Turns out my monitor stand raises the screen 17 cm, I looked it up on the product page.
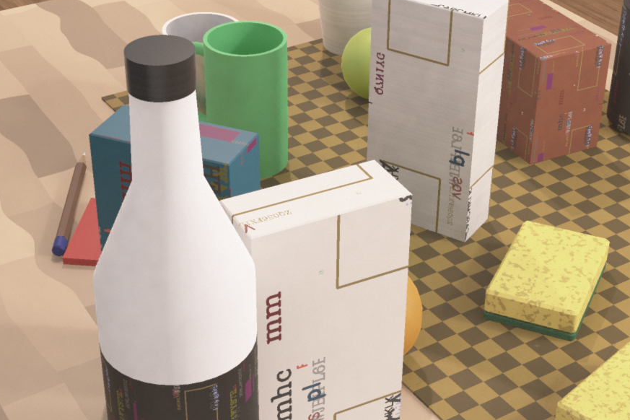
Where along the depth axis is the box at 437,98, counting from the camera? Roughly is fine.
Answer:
Around 89 cm.
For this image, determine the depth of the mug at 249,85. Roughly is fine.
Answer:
The camera is 97 cm from the mug at 249,85.
